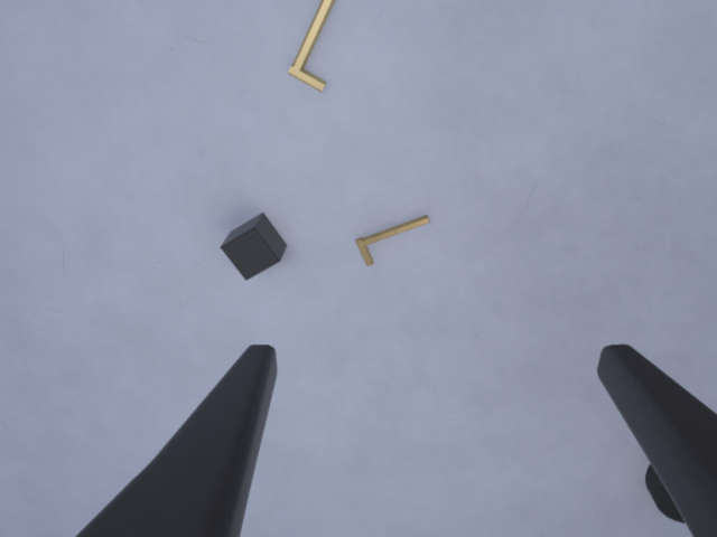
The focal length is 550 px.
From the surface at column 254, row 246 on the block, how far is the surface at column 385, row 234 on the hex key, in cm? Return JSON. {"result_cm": 9}
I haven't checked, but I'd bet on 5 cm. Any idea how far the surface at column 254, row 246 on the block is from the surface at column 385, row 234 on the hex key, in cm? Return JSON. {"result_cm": 9}
